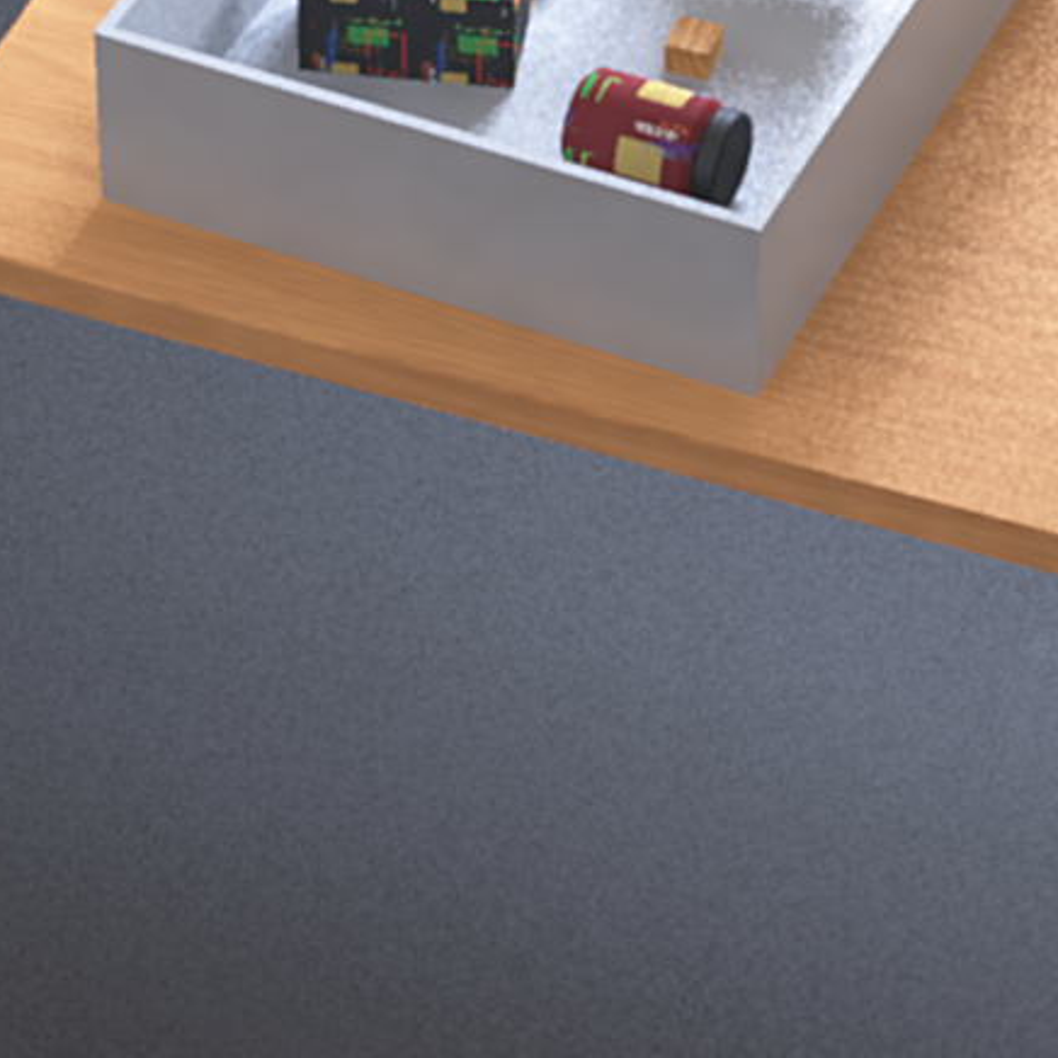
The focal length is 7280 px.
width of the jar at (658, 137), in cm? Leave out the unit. 5
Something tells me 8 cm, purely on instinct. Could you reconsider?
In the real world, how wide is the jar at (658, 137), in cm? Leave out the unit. 5
